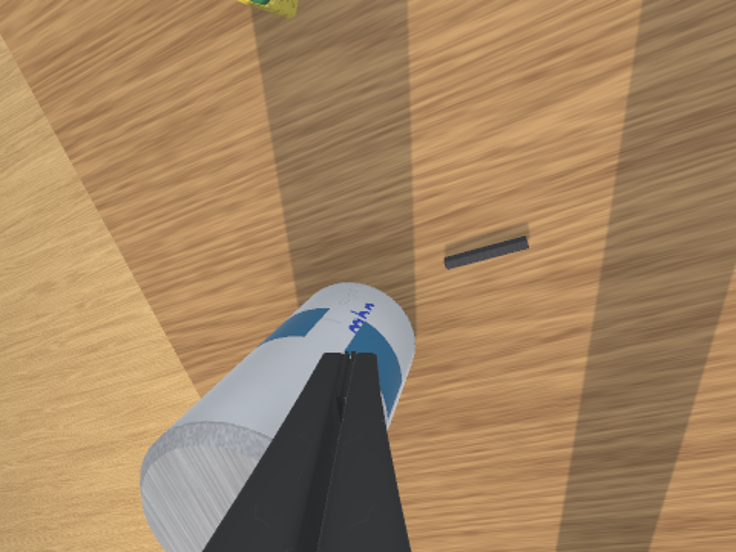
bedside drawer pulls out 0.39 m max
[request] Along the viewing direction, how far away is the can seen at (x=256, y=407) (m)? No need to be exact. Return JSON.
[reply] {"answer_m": 0.13}
